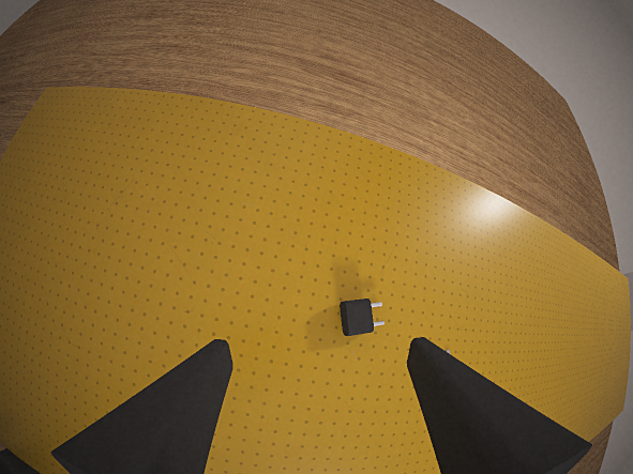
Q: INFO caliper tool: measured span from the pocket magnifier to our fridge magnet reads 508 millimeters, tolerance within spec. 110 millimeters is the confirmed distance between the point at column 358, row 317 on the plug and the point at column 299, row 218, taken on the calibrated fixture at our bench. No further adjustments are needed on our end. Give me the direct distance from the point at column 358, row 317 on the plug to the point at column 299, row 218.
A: 110 millimeters
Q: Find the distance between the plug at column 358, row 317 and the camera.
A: 232 millimeters
